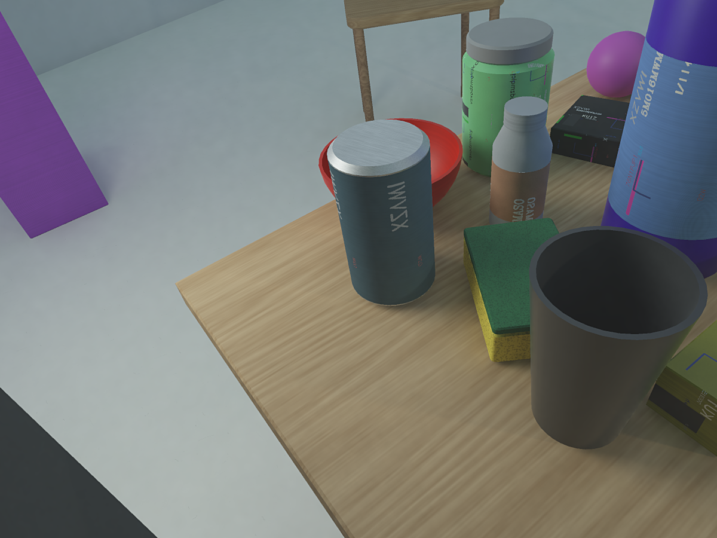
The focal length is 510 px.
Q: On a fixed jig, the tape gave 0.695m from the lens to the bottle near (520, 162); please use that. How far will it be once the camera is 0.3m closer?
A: 0.395m
